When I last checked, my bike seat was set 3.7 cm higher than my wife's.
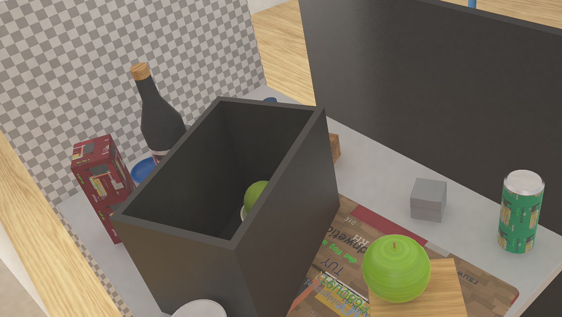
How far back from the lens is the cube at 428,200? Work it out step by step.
Real size: about 6.1 cm
Edges: (410, 197), (446, 202)
Apparent size = sqrt((446 - 410)^2 + (202 - 197)^2) = 36 px
Focal length: about 520 px
Depth = focal length * real size / apparent size = 520 * 6.1 / 36 = 88.1 cm
